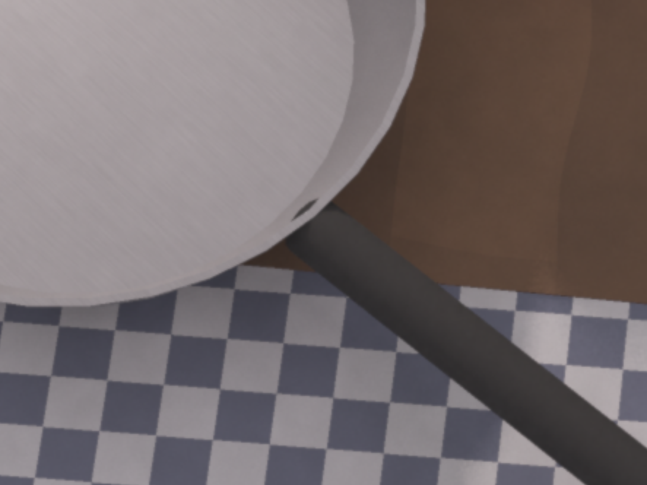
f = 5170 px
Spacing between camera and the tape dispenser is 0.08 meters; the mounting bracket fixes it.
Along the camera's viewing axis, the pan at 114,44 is 1.82 meters out.
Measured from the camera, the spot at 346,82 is 1.81 meters away.
